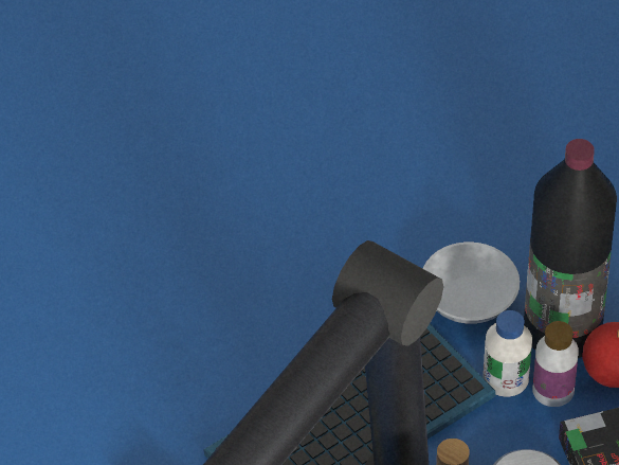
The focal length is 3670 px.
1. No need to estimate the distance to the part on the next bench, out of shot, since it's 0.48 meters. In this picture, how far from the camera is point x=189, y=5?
4.38 meters.
